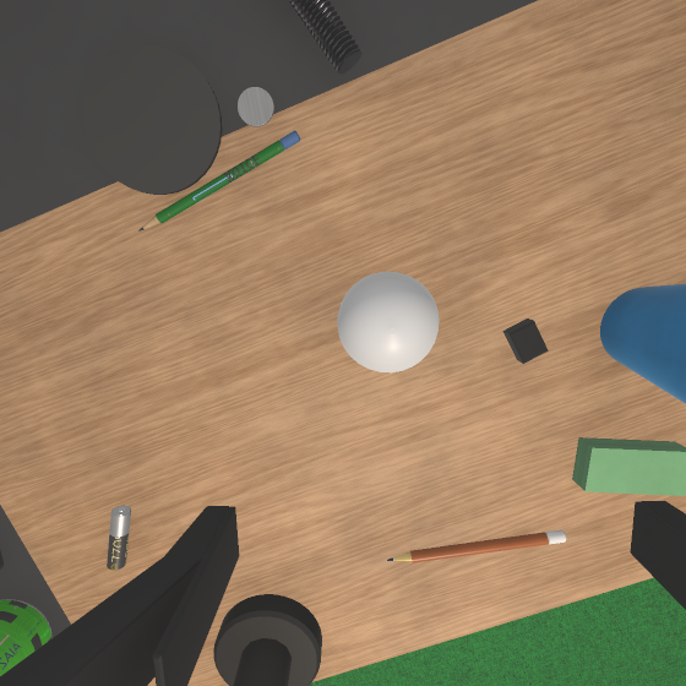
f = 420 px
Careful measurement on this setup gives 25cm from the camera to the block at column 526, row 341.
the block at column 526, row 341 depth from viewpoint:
25cm
